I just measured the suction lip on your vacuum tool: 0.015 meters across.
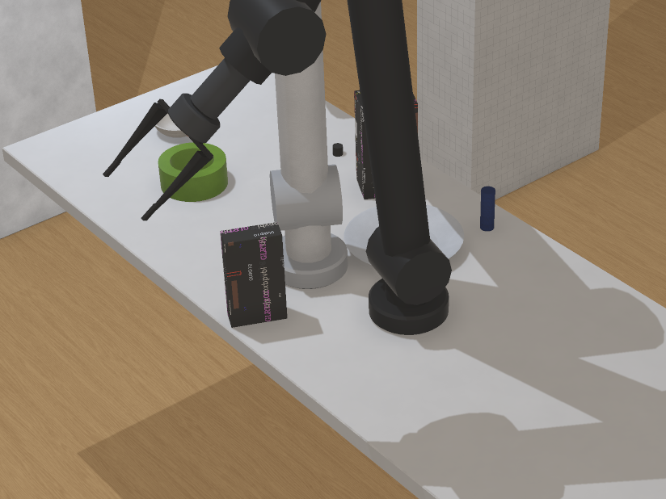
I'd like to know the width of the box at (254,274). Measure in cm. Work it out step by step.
Depth ≈ 238.3 cm
Edges: (224, 277), (283, 272)
Span in pixels = √((283 − 224)² + (277 − 272)²) = 59 px
Focal length ≈ 1600 px
Actual span = depth × span in pixels / focal length = 238.3 × 59 / 1600 = 8.8 cm
